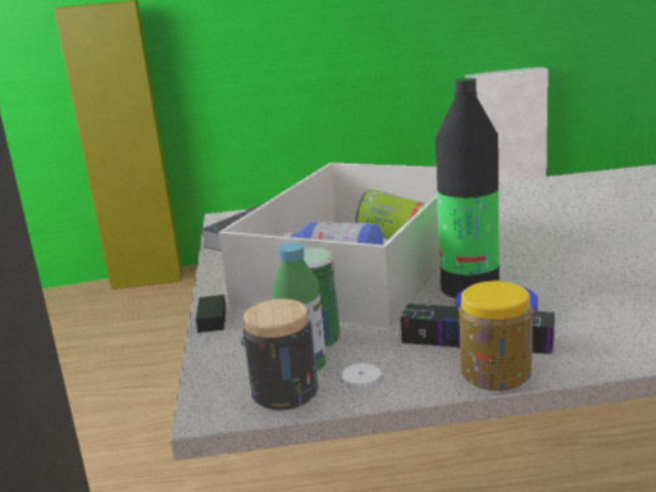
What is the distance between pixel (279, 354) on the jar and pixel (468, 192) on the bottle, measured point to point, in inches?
14.8

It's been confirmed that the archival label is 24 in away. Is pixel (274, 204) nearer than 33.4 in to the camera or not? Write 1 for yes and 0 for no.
0

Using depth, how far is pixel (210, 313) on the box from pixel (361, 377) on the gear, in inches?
11

